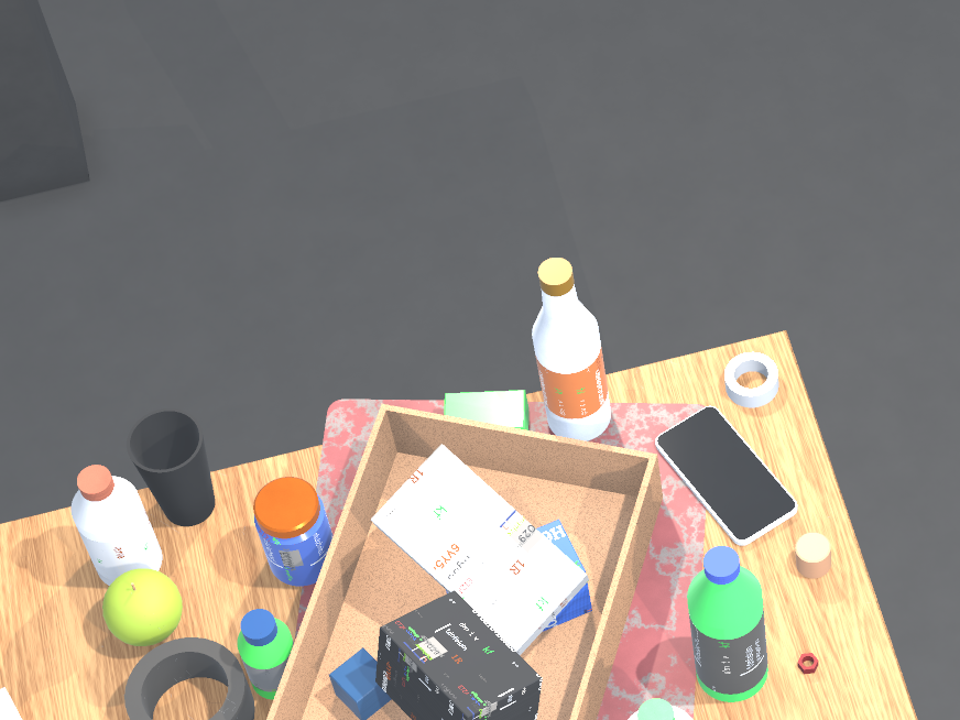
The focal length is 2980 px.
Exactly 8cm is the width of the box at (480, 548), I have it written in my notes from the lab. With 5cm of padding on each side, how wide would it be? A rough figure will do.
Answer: 18cm
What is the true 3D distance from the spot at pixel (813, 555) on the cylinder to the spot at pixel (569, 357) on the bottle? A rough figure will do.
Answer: Approximately 25cm
